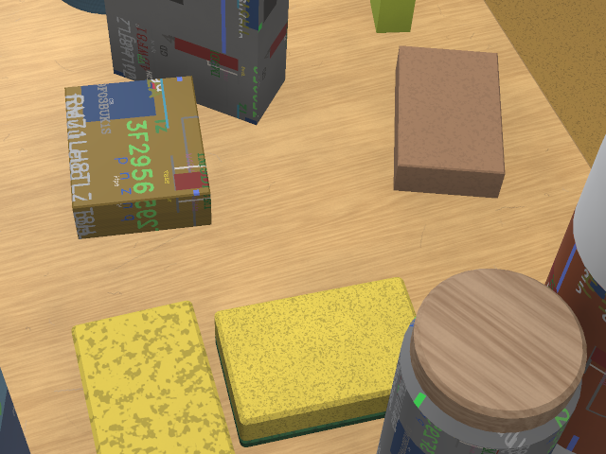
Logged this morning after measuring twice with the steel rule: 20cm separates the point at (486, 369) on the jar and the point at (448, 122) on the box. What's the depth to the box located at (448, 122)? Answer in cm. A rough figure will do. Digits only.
48
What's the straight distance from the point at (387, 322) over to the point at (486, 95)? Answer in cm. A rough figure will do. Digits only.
13
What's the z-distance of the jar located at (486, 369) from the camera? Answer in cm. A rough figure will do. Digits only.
30
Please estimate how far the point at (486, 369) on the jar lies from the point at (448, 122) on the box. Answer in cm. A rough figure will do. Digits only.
20
